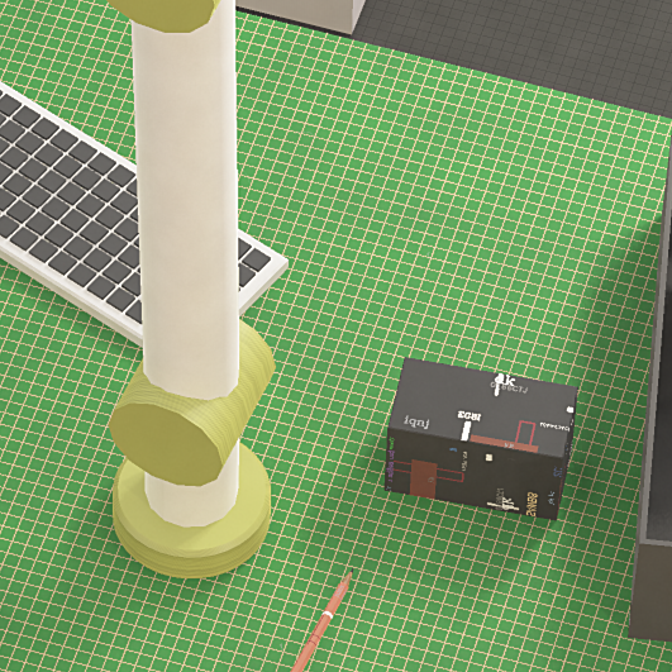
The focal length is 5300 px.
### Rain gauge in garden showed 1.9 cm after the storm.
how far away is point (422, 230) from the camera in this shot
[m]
4.11

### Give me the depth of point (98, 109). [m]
4.17

